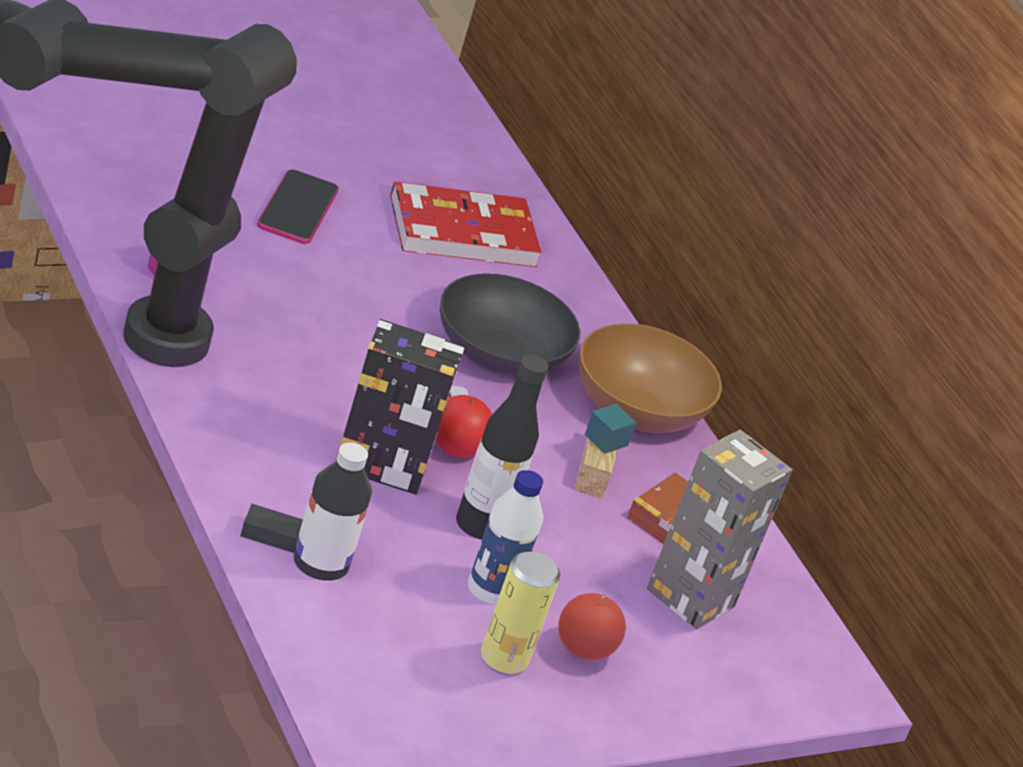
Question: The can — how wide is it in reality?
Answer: Maybe 0.05 m.

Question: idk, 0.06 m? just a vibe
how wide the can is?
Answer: My estimate is 0.05 m.

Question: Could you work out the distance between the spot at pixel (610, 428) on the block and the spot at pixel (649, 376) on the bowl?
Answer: I'd say 0.23 m.

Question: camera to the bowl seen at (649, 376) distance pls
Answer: The depth is 3.27 m.

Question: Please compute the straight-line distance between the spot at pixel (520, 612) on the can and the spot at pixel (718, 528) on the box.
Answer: Roughly 0.26 m.

